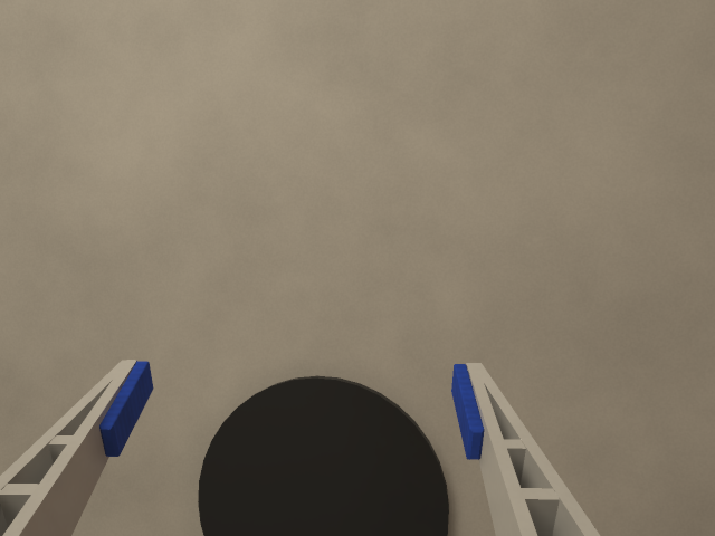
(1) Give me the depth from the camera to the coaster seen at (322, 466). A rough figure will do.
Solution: 21 centimeters.
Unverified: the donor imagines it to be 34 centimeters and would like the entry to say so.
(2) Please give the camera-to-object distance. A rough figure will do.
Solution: 21 centimeters.
